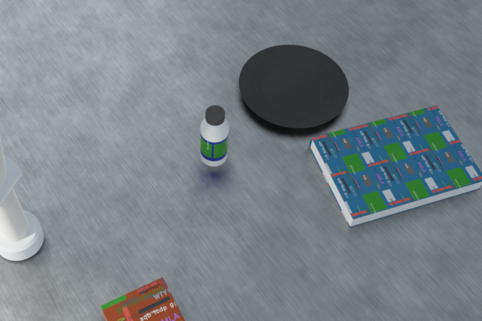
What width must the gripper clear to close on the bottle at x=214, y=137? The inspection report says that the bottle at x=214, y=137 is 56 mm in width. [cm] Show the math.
Real size ≈ 5.6 cm (given)
No estimate is needed, so the answer is 5.6 cm.
